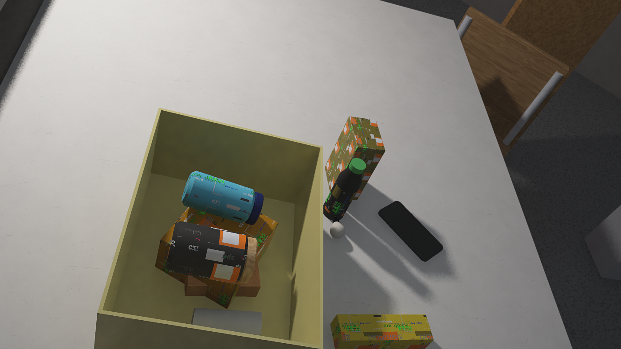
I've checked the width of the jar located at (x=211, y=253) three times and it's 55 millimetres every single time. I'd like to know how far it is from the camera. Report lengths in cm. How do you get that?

Real size ≈ 5.5 cm, as given
Opposite edges: (207, 278), (217, 228)
Apparent size = √((217 - 207)² + (278 - 228)²) = 51 px
Focal length ≈ 580 px
Depth = focal length × real size / apparent size = 580 × 5.5 / 51 = 62.5 cm
